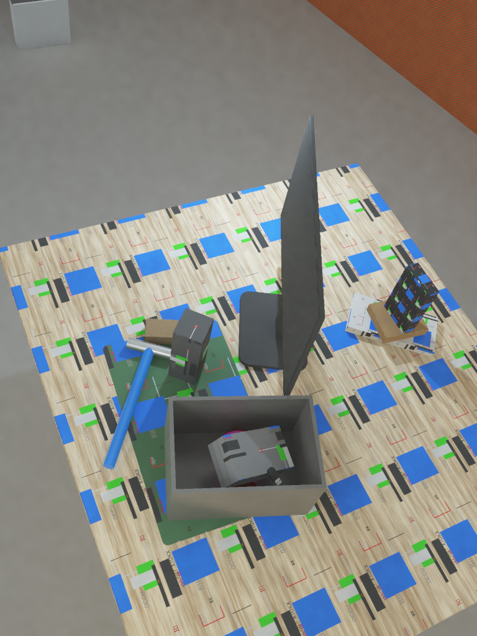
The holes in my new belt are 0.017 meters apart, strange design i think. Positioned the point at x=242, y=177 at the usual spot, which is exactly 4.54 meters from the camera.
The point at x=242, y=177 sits 4.54 meters from the camera.
